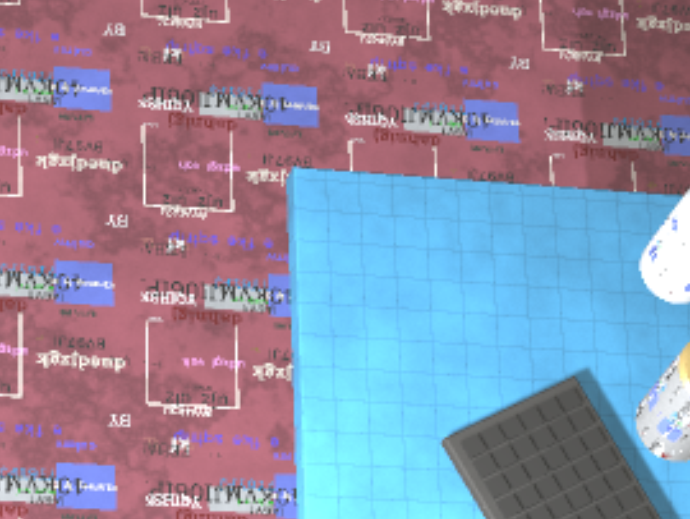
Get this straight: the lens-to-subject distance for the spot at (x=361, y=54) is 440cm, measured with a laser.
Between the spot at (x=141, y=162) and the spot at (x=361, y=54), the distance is 32cm.
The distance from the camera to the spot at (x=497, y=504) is 319cm.
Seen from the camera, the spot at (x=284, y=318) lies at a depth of 423cm.
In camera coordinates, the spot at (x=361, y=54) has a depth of 440cm.
